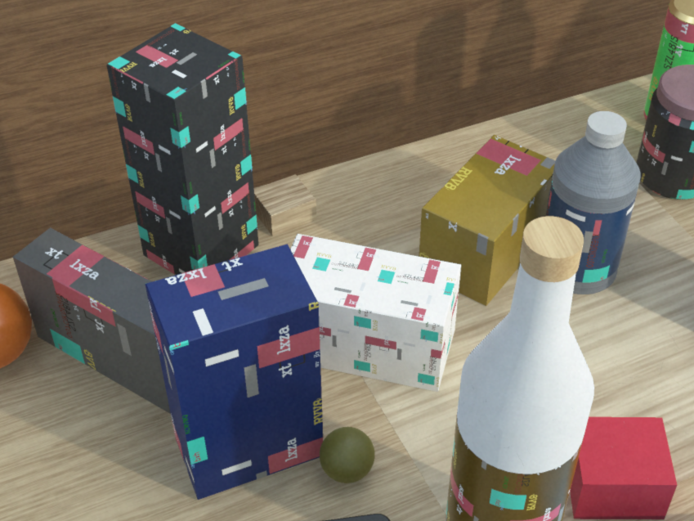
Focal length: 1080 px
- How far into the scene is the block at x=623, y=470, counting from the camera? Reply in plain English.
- 73.8 centimetres from the camera.
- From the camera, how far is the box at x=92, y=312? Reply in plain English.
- I'd estimate 80 centimetres.
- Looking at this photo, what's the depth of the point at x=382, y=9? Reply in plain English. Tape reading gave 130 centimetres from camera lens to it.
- The depth is 130 centimetres.
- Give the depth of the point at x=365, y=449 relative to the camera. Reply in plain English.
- The camera is 82.9 centimetres from the point at x=365, y=449.
